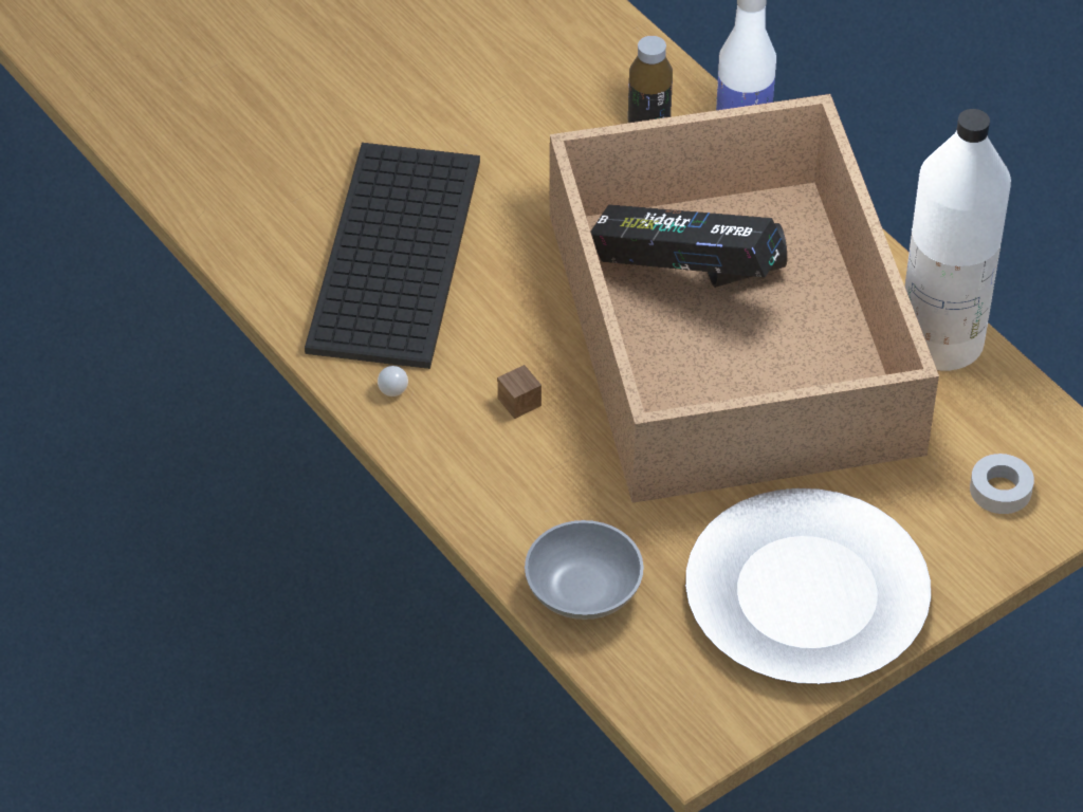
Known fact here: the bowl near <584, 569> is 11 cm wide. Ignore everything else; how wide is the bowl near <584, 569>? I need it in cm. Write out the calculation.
True size = 11.0 cm (your figure)
There's nothing to calculate: the width is 11.0 cm.
